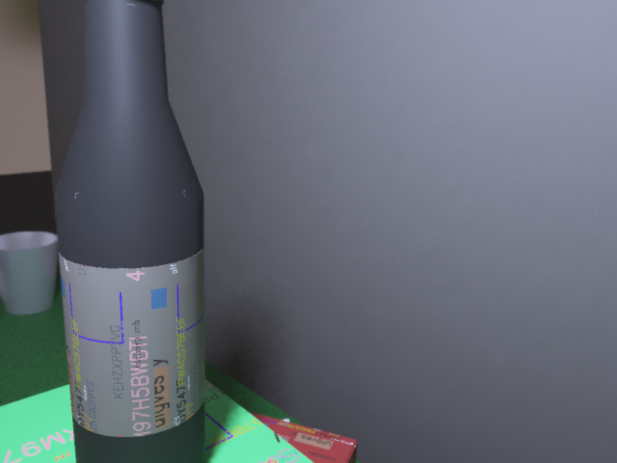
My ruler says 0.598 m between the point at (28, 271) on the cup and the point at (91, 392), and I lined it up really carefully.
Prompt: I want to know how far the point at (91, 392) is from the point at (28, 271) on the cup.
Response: 0.598 m

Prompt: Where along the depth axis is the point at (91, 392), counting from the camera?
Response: Approximately 0.326 m

